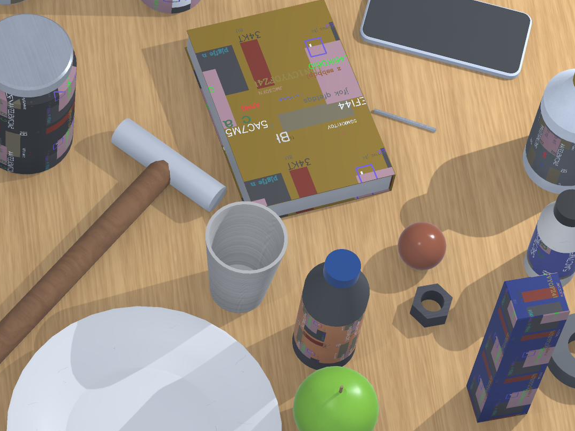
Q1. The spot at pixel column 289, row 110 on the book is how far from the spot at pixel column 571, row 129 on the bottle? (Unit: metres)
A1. About 0.26 m.

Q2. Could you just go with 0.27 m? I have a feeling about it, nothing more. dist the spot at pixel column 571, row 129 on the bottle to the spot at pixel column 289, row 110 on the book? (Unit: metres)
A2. About 0.26 m.

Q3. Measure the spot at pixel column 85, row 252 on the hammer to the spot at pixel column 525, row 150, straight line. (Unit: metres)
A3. About 0.42 m.

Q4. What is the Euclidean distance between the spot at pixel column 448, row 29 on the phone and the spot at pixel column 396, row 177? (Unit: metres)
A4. About 0.17 m.

